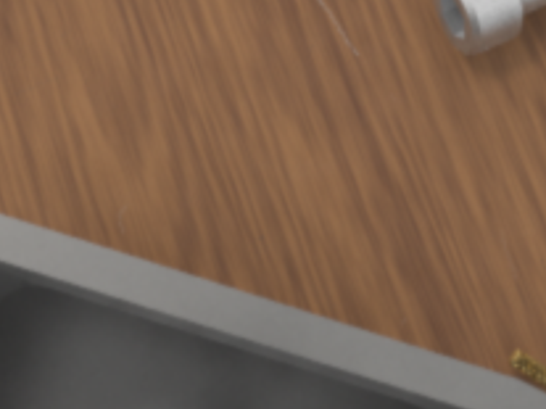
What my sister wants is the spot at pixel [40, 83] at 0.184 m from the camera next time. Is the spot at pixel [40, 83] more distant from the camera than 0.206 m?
yes

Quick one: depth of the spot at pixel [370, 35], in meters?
Roughly 0.261 m from the viewpoint.

